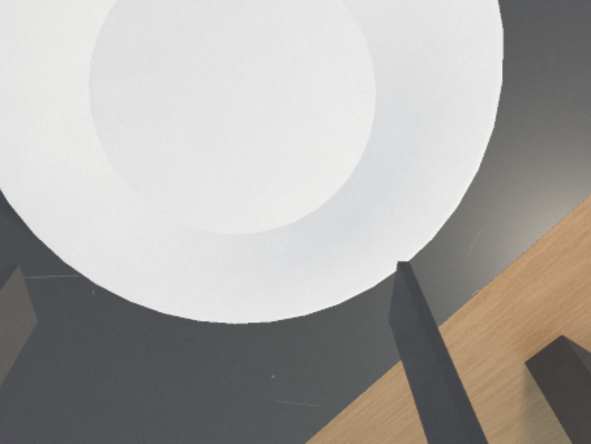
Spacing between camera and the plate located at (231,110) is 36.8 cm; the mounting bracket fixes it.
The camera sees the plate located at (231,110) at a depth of 36.8 cm.
